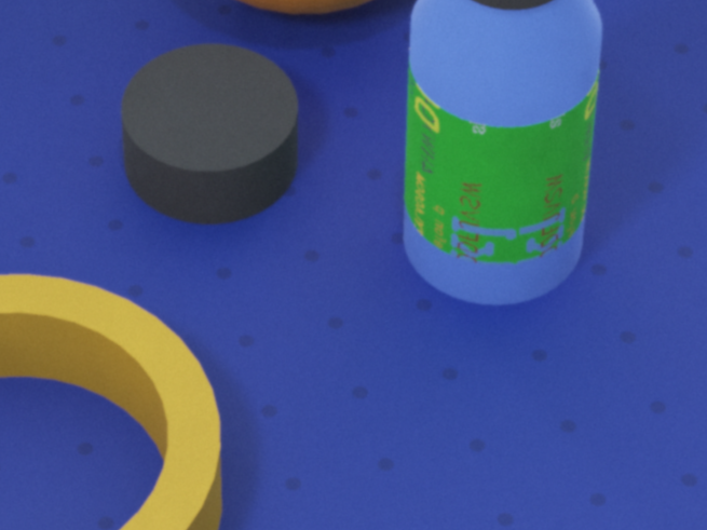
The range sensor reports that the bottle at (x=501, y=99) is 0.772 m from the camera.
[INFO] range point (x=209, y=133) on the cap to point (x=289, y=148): 0.021 m
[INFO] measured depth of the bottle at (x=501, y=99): 0.772 m
